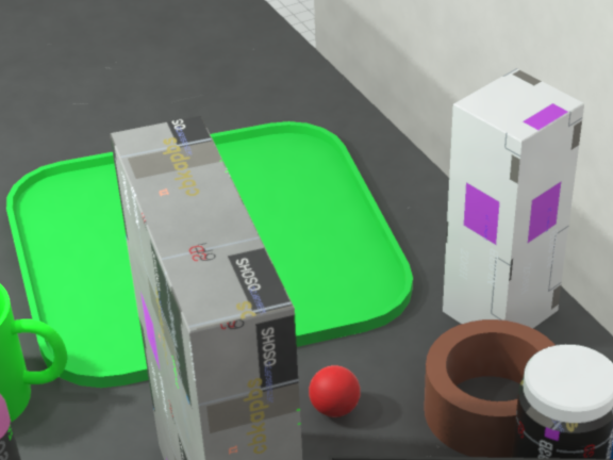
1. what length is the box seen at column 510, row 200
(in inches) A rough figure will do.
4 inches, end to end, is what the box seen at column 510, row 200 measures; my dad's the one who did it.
4 inches.
